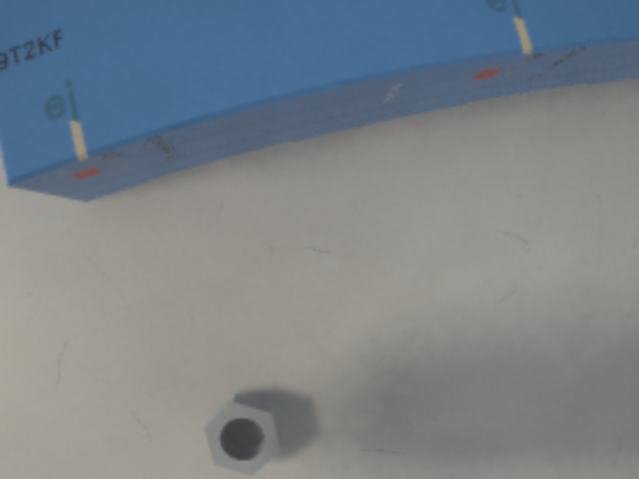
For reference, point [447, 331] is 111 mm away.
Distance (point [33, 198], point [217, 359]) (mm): 48
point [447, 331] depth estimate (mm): 111
